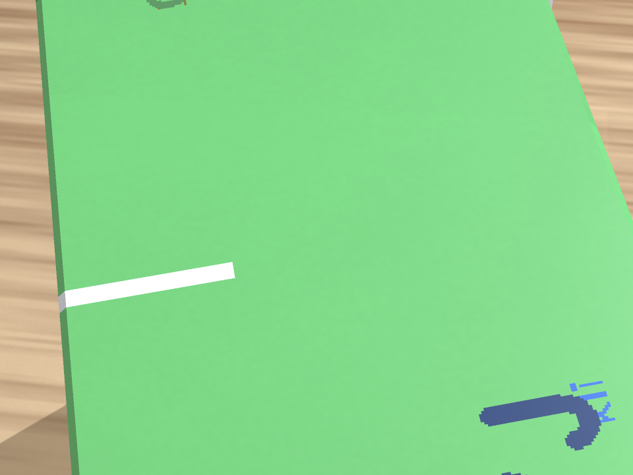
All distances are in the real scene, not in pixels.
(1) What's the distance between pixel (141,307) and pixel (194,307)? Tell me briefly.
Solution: 0.5cm or so.
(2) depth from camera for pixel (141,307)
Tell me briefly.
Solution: 13.1cm or so.
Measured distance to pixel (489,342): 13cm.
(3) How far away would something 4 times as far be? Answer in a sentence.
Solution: Going by the figure you gave, it's 52cm.
